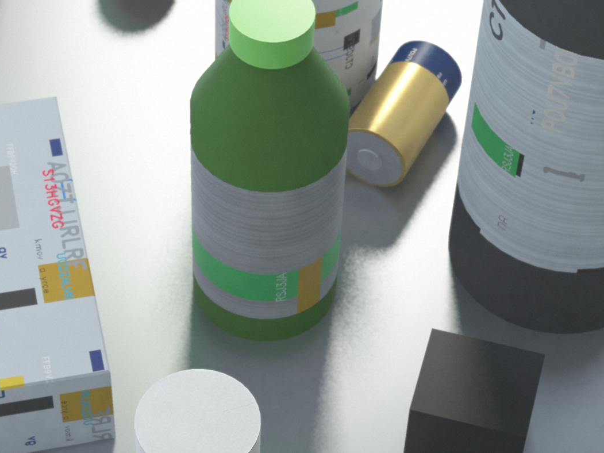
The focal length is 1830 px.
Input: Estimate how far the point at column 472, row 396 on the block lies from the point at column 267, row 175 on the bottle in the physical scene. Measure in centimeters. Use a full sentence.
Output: The vector from the point at column 267, row 175 on the bottle to the point at column 472, row 396 on the block has a length of 11 cm.
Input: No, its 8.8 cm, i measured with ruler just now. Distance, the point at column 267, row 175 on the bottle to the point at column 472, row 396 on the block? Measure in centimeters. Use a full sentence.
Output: Between the point at column 267, row 175 on the bottle and the point at column 472, row 396 on the block, the distance is 8.8 cm.
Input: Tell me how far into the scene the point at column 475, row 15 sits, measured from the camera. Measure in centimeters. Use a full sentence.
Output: In camera coordinates, the point at column 475, row 15 has a depth of 68.8 cm.
